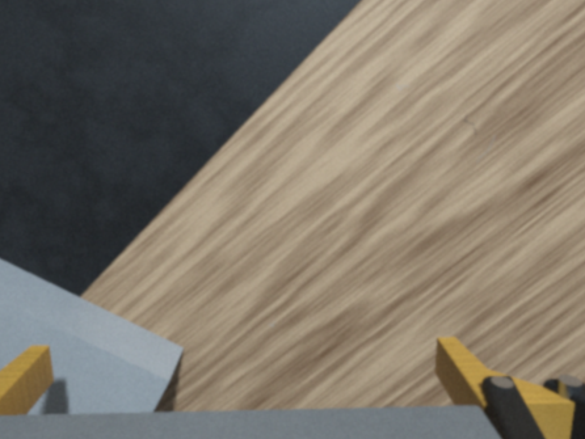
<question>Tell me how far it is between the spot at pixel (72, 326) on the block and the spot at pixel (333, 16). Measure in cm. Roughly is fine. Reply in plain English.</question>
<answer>approx 13 cm</answer>
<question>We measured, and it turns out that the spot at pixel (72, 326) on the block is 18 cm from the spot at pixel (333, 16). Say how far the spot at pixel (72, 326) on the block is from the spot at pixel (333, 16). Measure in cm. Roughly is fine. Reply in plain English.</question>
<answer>From what you told me, 18 cm.</answer>
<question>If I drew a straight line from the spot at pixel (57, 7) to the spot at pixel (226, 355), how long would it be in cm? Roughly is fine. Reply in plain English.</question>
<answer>It comes to 18 cm.</answer>
